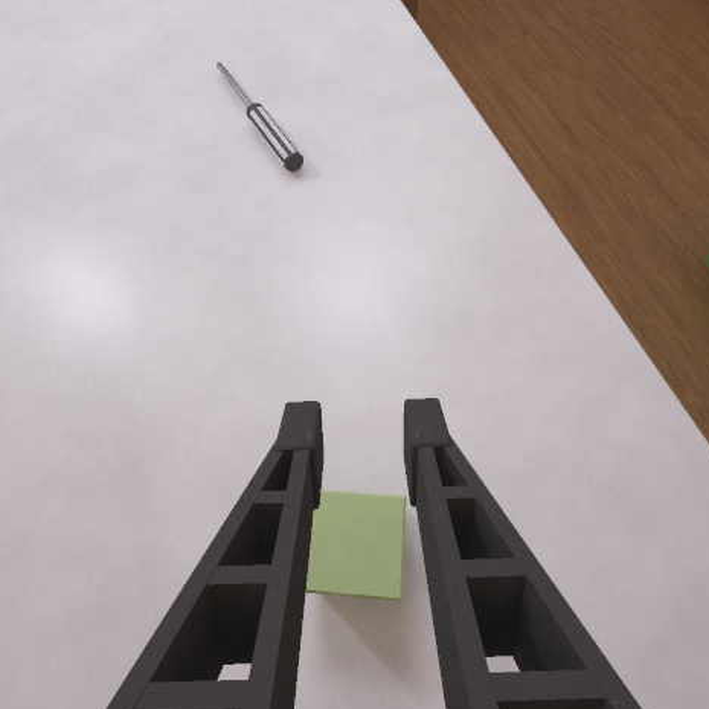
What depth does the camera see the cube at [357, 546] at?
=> 20 centimetres
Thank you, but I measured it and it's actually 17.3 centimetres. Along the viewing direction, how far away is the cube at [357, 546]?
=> 17.3 centimetres
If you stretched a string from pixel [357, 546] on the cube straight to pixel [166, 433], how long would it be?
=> 11.3 centimetres
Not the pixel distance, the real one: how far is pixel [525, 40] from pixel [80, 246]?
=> 177.6 centimetres
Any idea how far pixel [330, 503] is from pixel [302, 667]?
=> 6.4 centimetres
